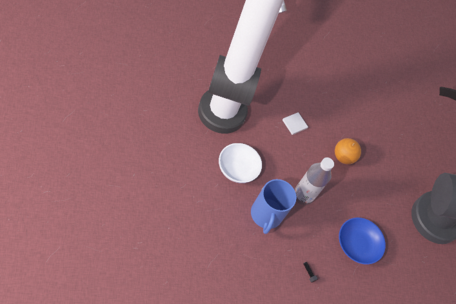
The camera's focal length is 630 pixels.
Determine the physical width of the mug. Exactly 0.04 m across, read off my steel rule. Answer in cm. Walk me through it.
Physical size = 4.0 cm (as stated)
There's nothing to calculate: the width is 4.0 cm.
